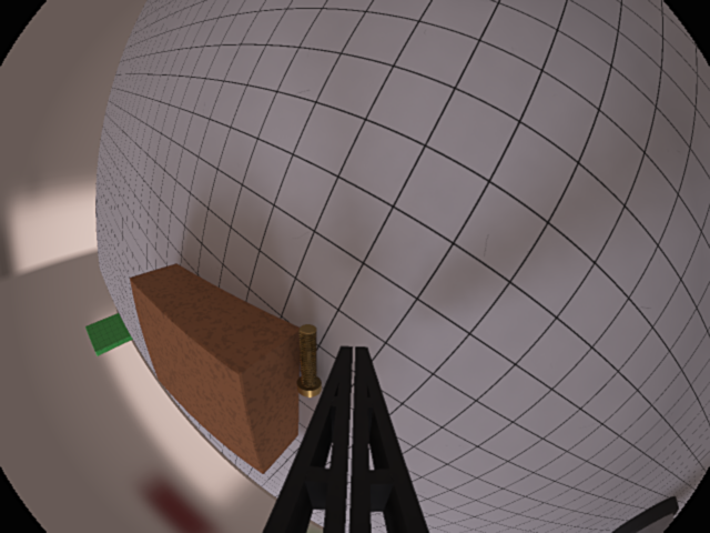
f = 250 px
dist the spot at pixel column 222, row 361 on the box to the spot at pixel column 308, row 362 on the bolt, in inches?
1.5 inches
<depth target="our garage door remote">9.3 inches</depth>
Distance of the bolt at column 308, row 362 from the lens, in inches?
4.2 inches
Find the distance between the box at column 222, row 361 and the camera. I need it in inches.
3.3 inches
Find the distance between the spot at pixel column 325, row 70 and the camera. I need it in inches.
3.2 inches
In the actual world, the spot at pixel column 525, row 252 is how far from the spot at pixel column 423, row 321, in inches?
1.7 inches
